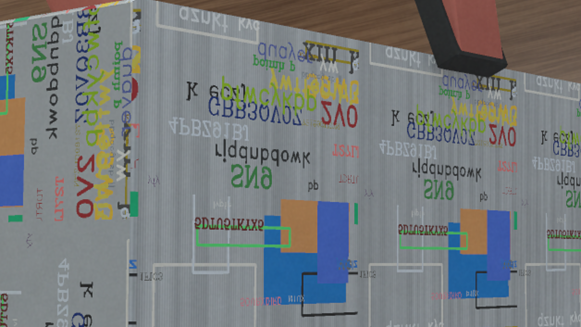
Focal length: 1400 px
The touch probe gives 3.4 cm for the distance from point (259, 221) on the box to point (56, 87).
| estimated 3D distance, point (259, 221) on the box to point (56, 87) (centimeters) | 3.4 |
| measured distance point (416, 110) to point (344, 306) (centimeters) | 3.7 |
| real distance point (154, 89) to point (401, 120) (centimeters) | 5.3 |
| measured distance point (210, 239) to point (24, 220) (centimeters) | 2.7 |
